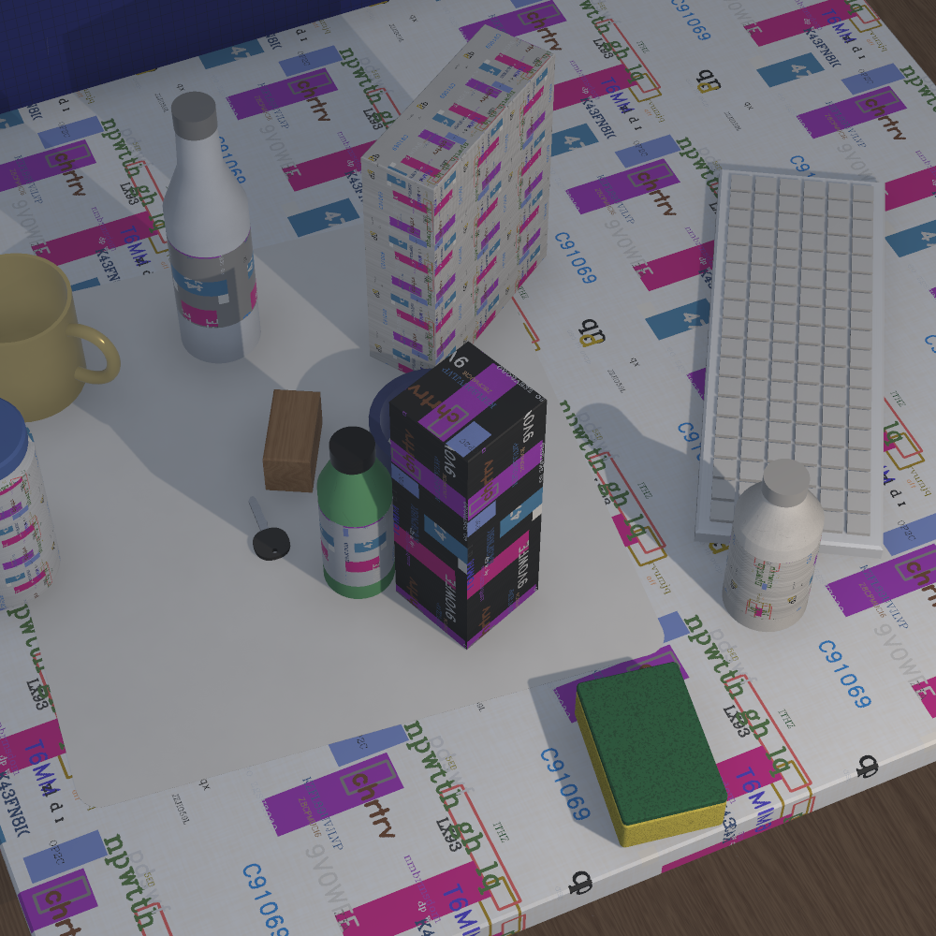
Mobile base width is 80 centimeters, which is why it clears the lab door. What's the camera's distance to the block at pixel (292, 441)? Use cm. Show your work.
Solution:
Physical span: about 3.7 cm
Edges: (266, 437), (318, 444)
Span in pixels = sqrt((318 - 266)^2 + (444 - 437)^2) = 52 px
Focal length: about 2330 px
Distance from the camera = focal length * physical span / span in pixels = 2330 * 3.7 / 52 = 165.8 cm
